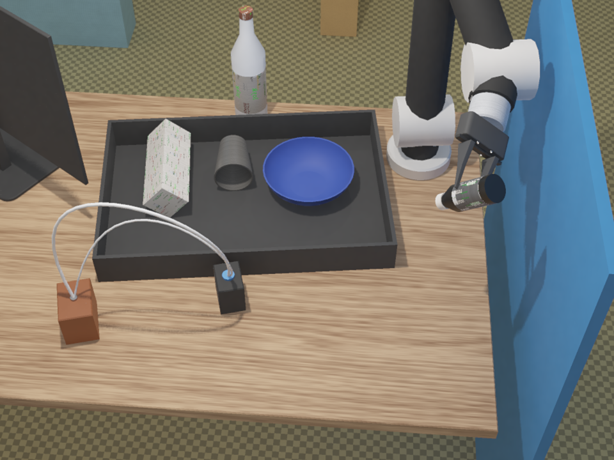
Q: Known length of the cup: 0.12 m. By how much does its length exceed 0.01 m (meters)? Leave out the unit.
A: 0.11
